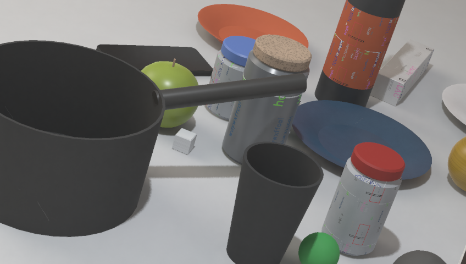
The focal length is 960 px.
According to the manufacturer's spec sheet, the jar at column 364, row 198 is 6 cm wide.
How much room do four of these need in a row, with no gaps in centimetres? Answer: 24 centimetres
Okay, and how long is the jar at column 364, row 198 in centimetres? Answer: 12.3 centimetres
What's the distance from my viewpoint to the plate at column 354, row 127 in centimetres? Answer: 130.8 centimetres
